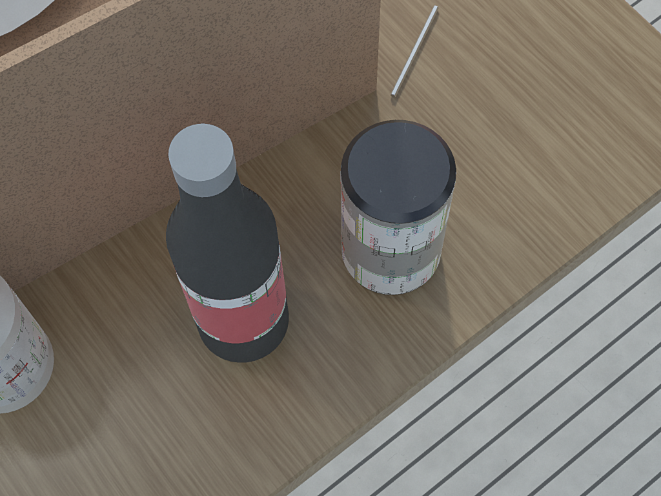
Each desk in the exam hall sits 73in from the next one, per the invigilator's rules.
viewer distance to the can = 24.9in.
